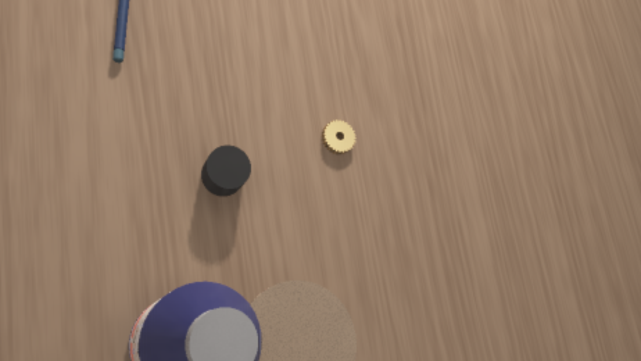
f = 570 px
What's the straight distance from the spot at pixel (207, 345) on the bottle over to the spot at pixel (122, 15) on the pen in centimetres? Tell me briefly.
approx 30.7 cm
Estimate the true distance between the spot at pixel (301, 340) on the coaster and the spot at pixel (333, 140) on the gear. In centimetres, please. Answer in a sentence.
The distance is about 16.6 cm.
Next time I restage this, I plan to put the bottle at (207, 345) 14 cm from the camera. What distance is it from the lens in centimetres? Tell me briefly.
Maybe 24.2 cm.
